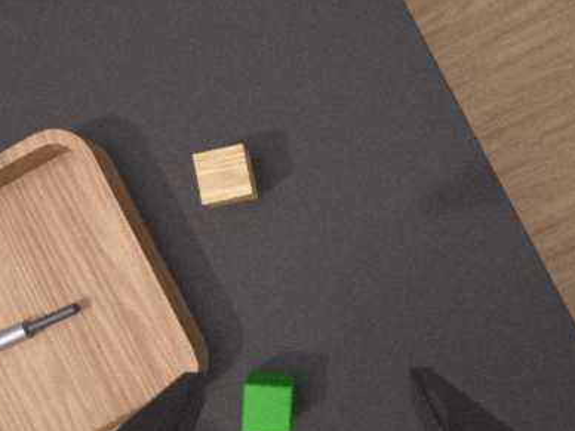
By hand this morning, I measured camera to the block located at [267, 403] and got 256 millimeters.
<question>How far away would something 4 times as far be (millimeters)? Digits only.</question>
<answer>1024</answer>
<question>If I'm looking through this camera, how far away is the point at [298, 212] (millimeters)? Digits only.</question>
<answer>286</answer>
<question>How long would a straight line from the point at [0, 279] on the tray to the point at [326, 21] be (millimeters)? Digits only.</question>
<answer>250</answer>
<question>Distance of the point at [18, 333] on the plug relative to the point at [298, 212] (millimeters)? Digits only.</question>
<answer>174</answer>
